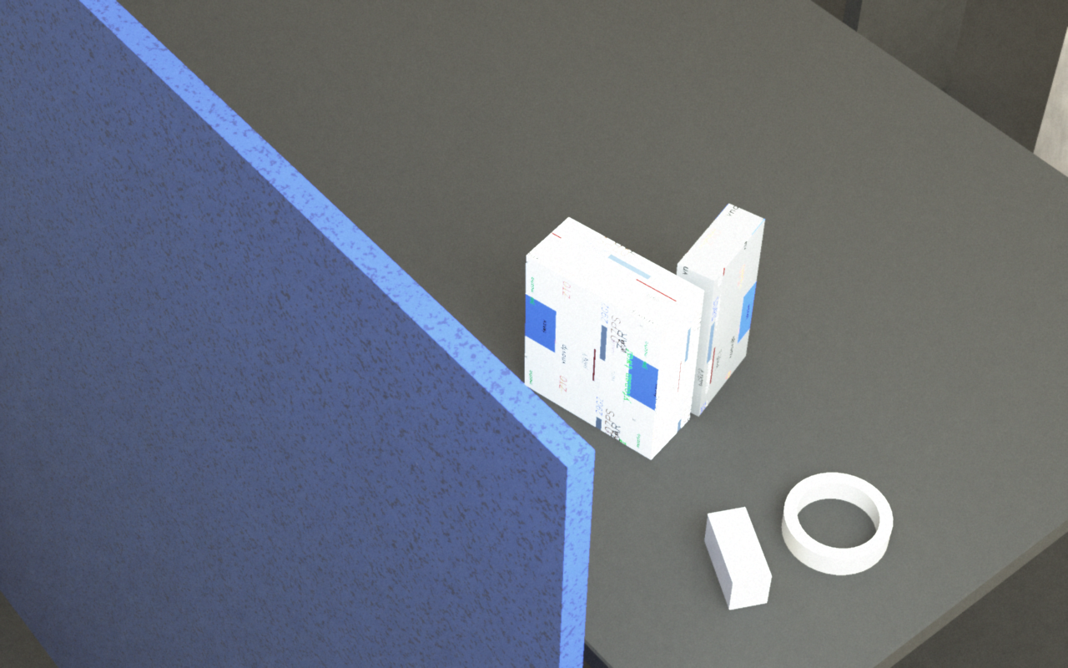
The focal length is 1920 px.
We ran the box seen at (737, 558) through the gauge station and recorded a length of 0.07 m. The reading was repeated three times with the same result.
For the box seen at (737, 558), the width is 0.04 m.
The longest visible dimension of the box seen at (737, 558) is 0.07 m.
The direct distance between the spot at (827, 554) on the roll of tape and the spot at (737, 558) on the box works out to 0.07 m.
